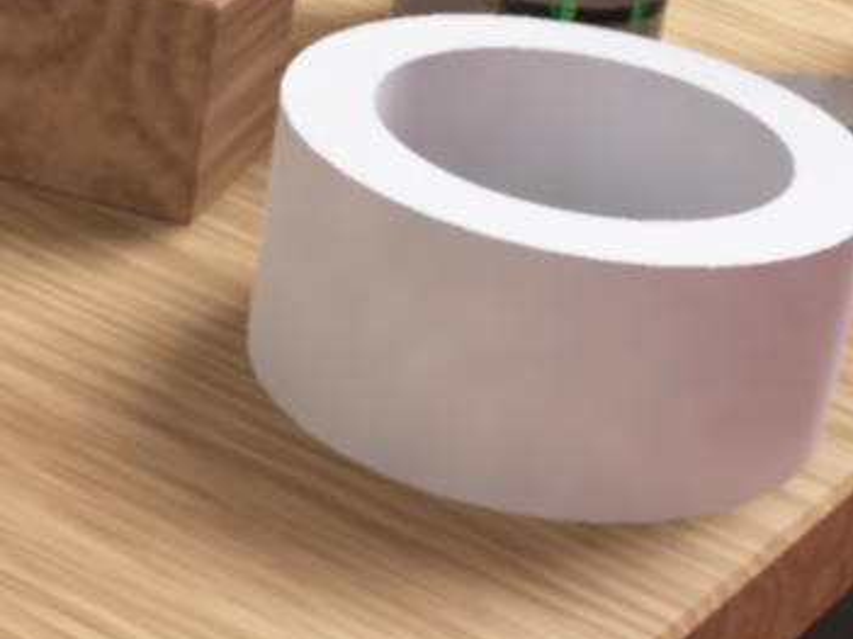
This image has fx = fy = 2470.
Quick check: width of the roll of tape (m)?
0.102
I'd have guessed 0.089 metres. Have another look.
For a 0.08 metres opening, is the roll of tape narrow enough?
no
